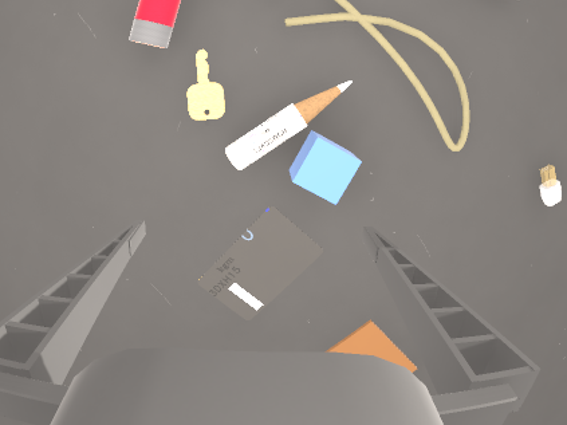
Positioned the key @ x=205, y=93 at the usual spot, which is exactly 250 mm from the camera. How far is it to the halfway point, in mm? 125 mm
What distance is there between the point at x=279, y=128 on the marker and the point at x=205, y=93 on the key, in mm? 55 mm
